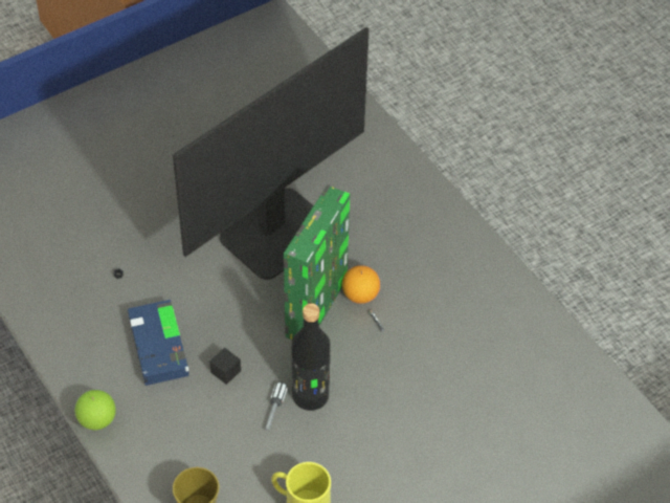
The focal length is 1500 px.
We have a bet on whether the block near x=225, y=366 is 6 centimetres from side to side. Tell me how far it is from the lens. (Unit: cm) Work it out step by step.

Actual size ≈ 5.8 cm
Opposite edges: (215, 355), (235, 375)
Apparent size = √((235 − 215)² + (375 − 355)²) = 28 px
Distance from the camera = focal length × actual size ÷ apparent size = 1500 × 5.8 ÷ 28 = 310.7 cm
